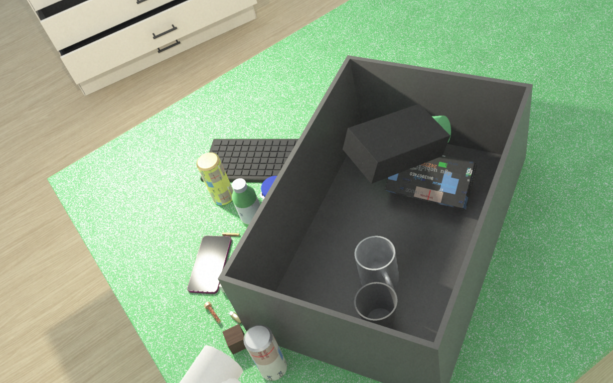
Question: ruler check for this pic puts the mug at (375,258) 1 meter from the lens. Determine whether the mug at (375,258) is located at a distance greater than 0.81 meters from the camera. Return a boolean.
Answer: true

